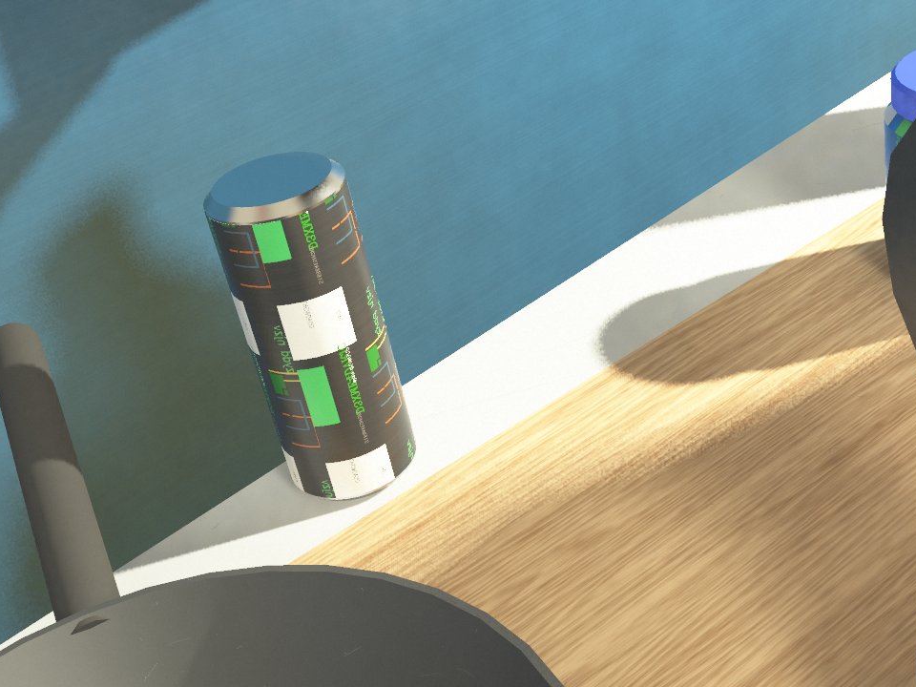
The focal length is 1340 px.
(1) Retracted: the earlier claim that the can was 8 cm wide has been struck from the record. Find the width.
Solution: approx. 5 cm
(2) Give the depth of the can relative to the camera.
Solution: approx. 50 cm
